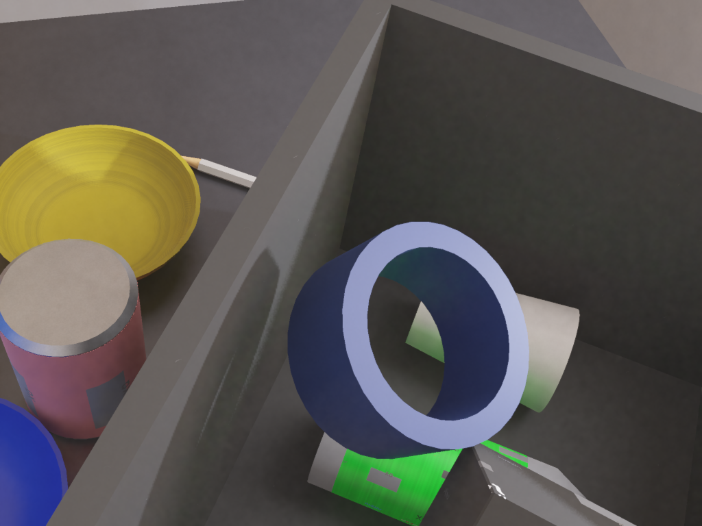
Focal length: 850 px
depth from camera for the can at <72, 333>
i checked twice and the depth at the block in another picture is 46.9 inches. 17 inches
